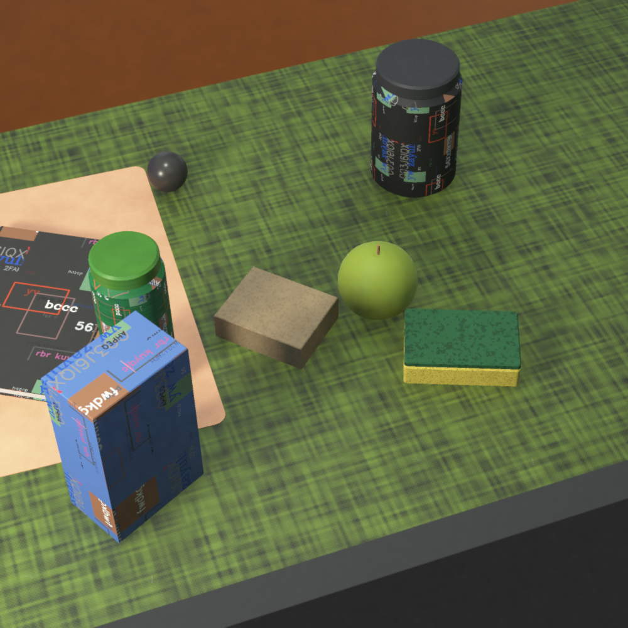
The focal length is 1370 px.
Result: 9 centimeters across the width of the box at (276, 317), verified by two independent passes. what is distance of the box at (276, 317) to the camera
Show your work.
Physical size = 9.0 cm, as given
Edges: (228, 297), (325, 335)
Size in pixels = sqrt((325 - 228)^2 + (335 - 297)^2) = 104 px
Distance from the camera = focal length * physical size / size in pixels = 1370 * 9.0 / 104 = 118.6 cm
